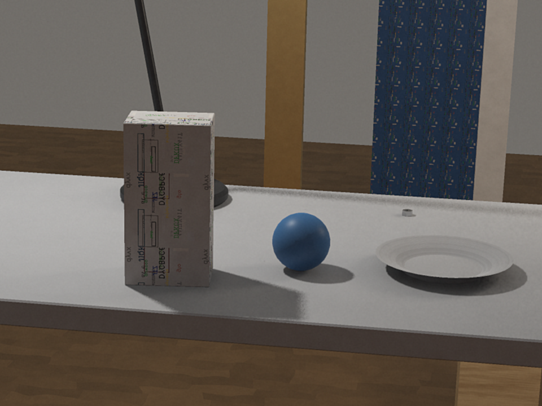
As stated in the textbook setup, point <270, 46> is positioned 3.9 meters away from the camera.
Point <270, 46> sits 3.9 meters from the camera.
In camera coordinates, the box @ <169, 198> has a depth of 1.36 meters.
